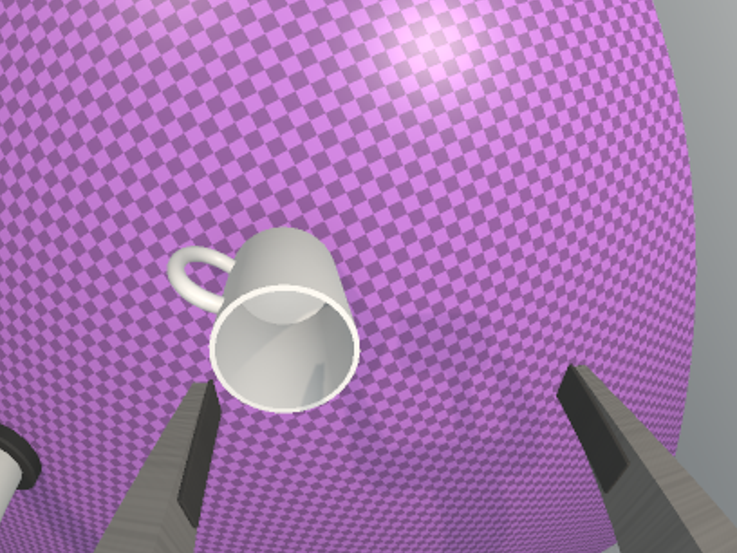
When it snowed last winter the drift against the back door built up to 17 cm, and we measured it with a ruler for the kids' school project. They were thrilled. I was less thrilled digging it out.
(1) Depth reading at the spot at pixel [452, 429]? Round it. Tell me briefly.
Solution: Somewhere near 39 cm.
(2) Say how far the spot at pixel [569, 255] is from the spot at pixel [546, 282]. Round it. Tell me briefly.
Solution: Around 3 cm.
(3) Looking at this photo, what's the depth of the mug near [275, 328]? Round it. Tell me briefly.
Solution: That's 30 cm.
